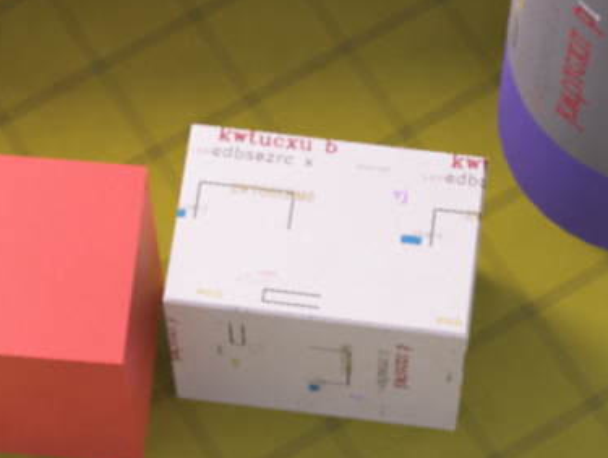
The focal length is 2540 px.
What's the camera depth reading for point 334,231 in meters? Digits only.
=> 0.56
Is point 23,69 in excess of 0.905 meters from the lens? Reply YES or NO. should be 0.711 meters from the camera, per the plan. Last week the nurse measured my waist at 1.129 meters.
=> NO
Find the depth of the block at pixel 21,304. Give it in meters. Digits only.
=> 0.549
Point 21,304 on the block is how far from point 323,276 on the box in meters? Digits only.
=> 0.066
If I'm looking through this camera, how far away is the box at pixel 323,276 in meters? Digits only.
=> 0.556
